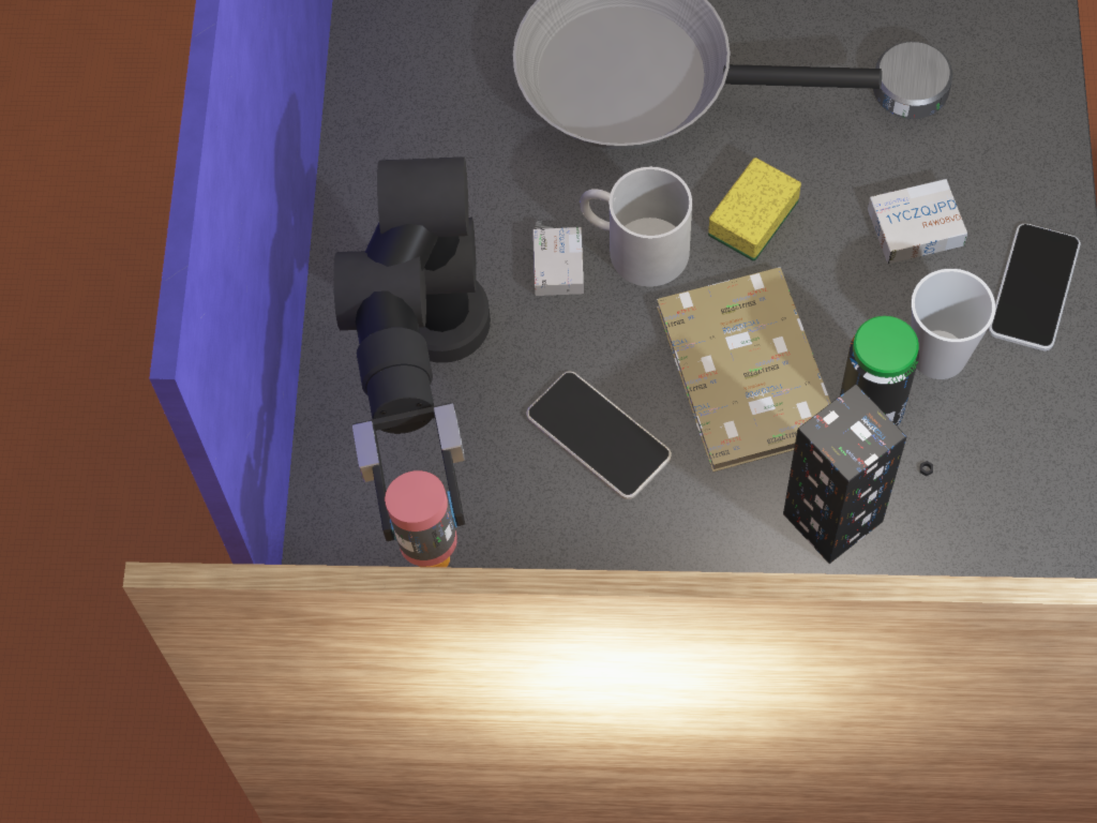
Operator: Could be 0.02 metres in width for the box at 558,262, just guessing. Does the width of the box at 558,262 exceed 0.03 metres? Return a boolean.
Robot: True
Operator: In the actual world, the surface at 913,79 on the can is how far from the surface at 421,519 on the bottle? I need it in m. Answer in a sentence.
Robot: The distance is about 0.85 metres.
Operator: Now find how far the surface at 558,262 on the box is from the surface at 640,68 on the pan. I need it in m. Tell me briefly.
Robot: About 0.28 metres.
